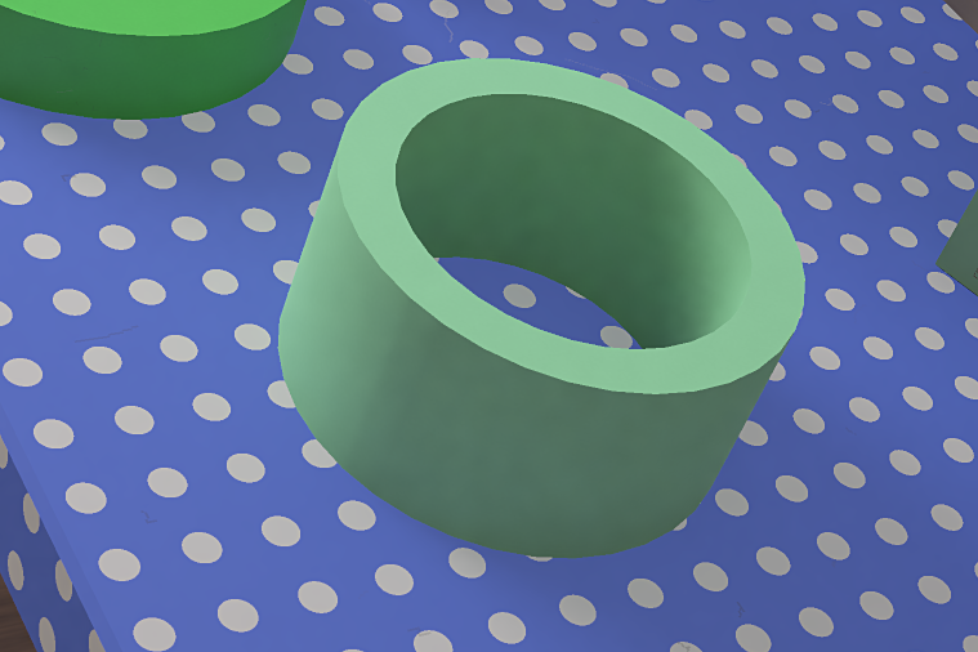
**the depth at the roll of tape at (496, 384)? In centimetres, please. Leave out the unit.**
44.1

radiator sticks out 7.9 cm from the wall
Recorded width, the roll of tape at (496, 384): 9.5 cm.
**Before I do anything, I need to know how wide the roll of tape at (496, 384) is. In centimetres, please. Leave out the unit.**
9.5

